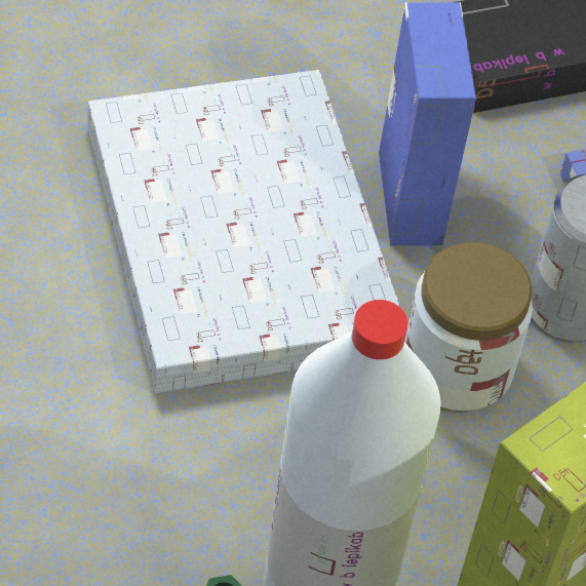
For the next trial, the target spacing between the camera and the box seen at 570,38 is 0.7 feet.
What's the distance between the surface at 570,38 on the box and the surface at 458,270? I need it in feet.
1

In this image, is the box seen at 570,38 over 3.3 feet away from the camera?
yes

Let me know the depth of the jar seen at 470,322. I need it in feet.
4.8

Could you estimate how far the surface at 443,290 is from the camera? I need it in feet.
4.8

